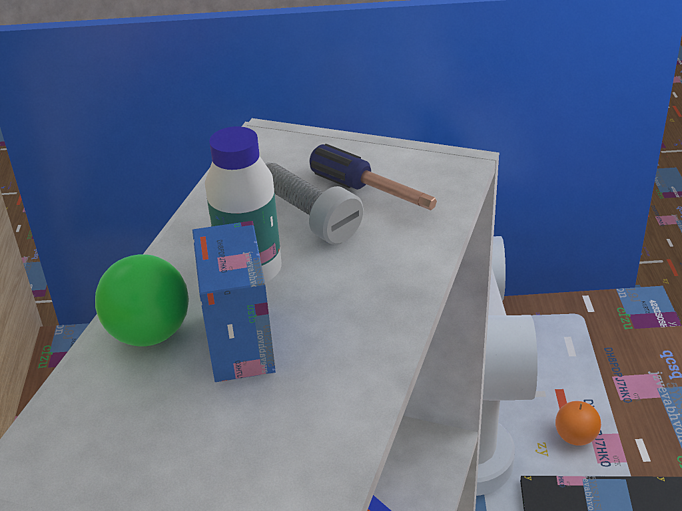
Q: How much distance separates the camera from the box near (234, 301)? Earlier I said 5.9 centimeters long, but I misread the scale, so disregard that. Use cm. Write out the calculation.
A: Actual size ≈ 9.2 cm
Opposite edges: (222, 225), (245, 376)
Apparent size = √((245 − 222)² + (376 − 225)²) = 153 px
Focal length ≈ 990 px
Distance from the camera = focal length × actual size ÷ apparent size = 990 × 9.2 ÷ 153 = 59.5 cm
